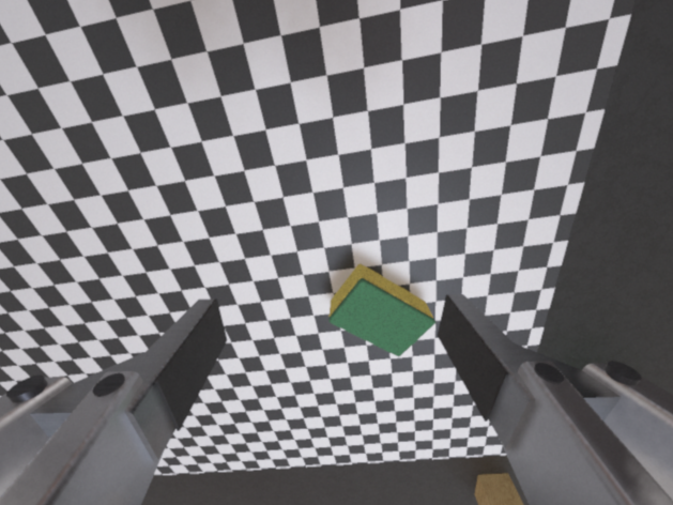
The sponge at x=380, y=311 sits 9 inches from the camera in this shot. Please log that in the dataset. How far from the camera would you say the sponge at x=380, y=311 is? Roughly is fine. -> 9 inches.
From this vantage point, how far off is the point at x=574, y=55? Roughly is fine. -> 7 inches.
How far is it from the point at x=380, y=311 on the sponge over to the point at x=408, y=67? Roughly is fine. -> 8 inches.
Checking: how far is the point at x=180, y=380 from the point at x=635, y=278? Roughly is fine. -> 83 inches.
